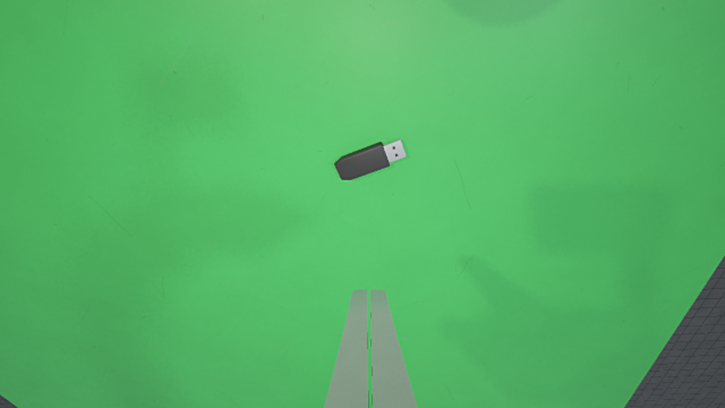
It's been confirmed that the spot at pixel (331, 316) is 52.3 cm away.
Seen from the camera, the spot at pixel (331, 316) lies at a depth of 52.3 cm.
